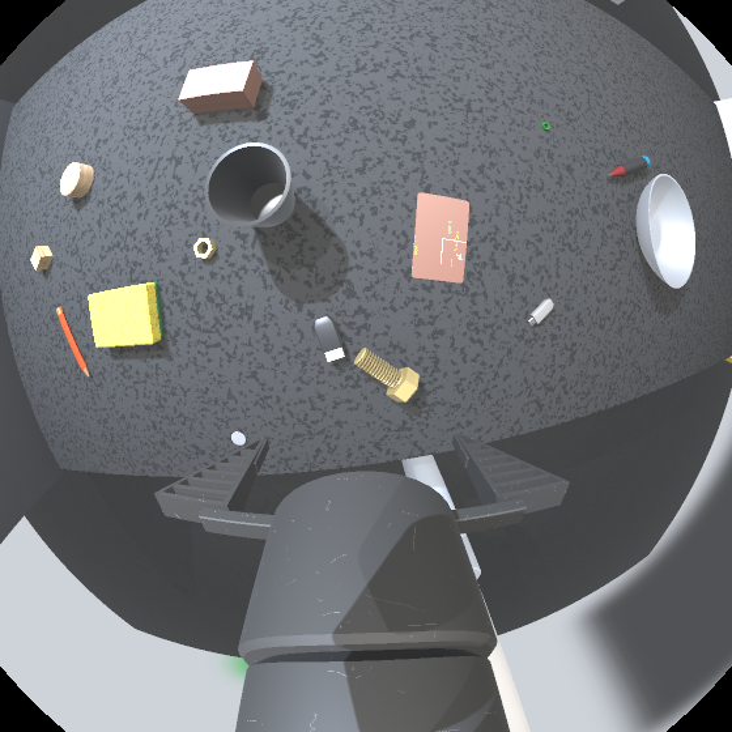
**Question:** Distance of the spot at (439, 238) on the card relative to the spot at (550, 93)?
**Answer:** 274 millimetres

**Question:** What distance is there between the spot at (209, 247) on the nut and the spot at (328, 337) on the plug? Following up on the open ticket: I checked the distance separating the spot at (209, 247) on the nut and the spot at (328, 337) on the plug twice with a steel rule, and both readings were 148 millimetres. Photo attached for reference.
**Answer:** 148 millimetres

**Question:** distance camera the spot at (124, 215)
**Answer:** 222 millimetres

